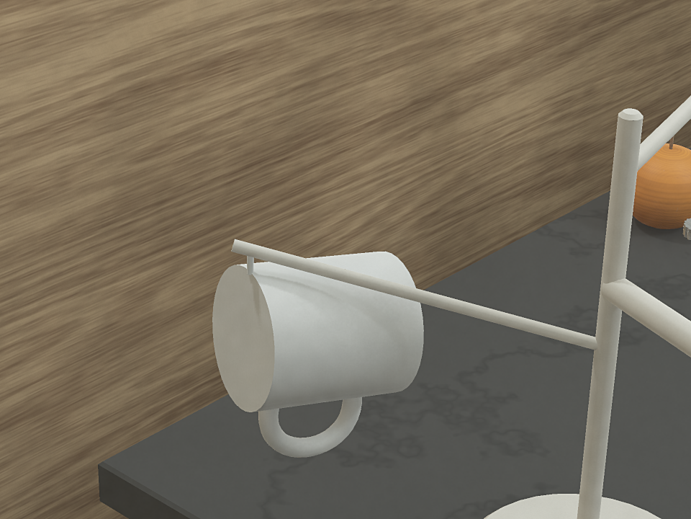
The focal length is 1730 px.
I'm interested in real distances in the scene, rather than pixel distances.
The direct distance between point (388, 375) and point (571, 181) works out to 83 cm.
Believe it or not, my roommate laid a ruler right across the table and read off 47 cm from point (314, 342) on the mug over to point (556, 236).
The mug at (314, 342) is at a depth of 80 cm.
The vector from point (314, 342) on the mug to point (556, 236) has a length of 47 cm.
